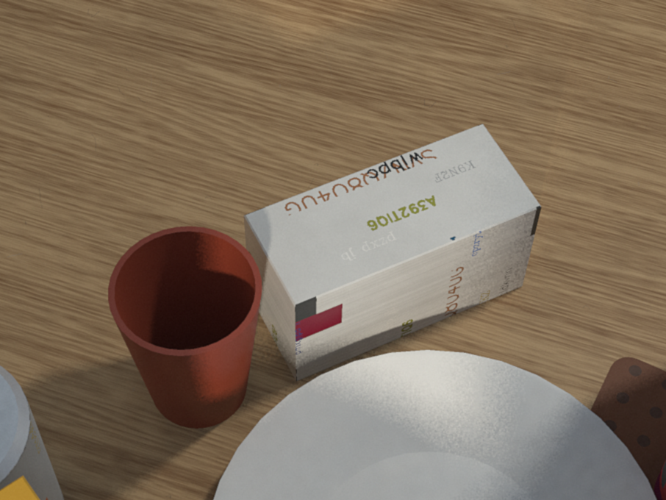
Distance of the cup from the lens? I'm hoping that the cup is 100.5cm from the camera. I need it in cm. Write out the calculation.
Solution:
Physical size ≈ 6.7 cm
Edges: (131, 355), (261, 292)
Size in pixels = √((261 - 131)² + (355 - 292)²) = 144 px
Focal length ≈ 1350 px
Depth = focal length · physical size / size in pixels = 1350 · 6.7 / 144 = 62.8 cm
